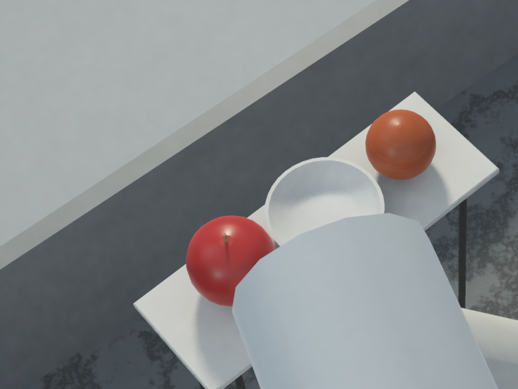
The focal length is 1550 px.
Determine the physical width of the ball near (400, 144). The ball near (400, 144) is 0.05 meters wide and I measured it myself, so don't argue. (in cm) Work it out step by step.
Physical size ≈ 5.0 cm (as stated)
Answer: 5.0 cm
